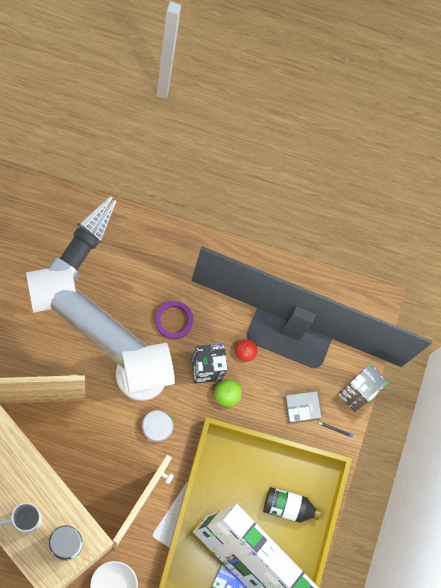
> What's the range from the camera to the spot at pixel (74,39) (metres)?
5.06 metres
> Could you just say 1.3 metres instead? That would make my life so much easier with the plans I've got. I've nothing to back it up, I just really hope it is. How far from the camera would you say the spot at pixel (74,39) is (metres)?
5.06 metres
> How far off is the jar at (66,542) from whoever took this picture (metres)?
3.52 metres
